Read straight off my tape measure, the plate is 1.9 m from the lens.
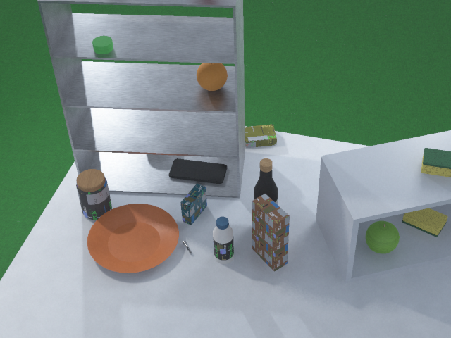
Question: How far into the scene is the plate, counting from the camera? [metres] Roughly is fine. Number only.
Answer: 1.9

